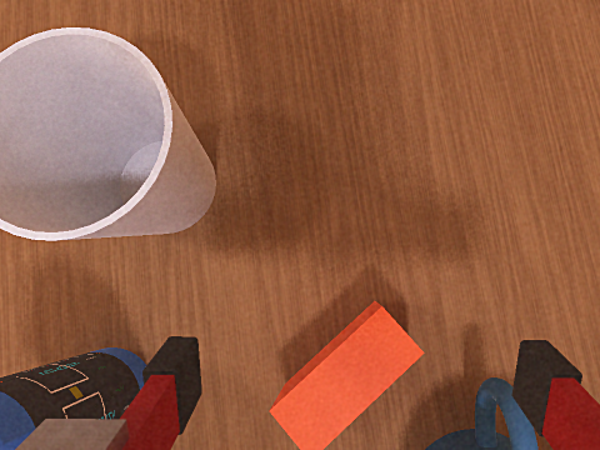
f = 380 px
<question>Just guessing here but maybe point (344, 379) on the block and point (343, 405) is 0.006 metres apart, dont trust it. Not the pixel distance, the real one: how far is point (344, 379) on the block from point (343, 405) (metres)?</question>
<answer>About 0.011 metres, straight-line.</answer>
